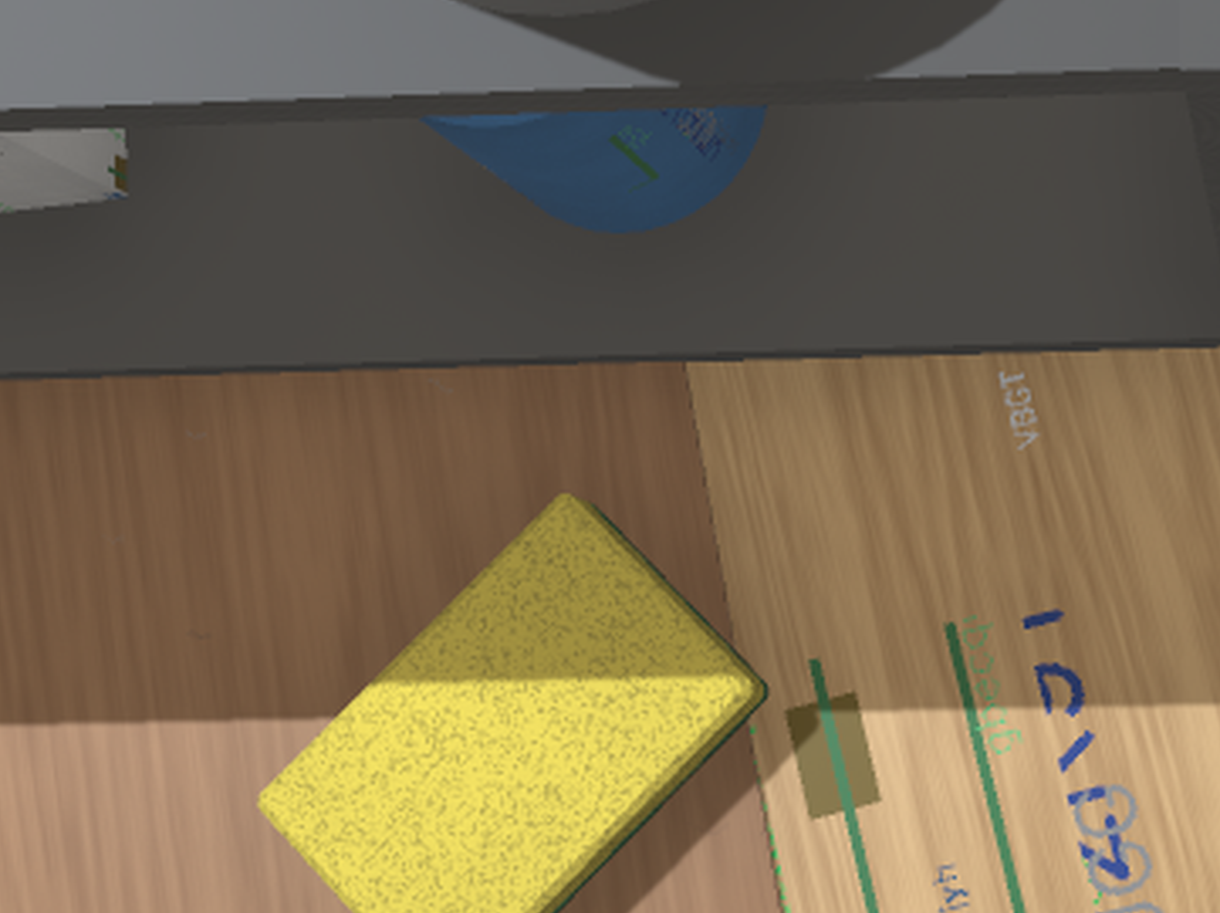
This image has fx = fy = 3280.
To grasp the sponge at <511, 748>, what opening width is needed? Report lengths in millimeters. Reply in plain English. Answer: 66 mm or so.
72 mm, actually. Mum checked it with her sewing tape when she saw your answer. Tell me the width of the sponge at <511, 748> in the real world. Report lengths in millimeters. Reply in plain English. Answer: 72 mm
